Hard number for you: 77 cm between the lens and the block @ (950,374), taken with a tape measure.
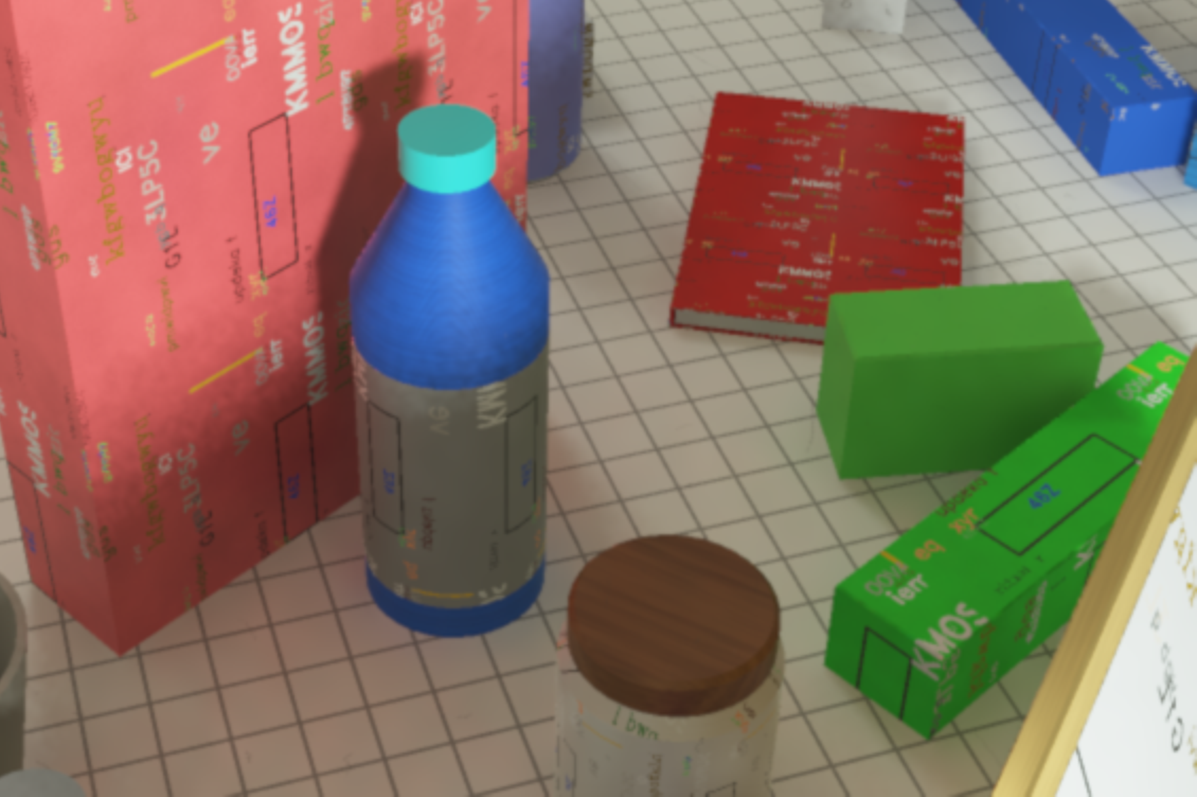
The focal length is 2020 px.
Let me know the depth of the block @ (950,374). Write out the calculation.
Distance = 77.0 cm (given)
No estimate is needed, so the answer is 77.0 cm.
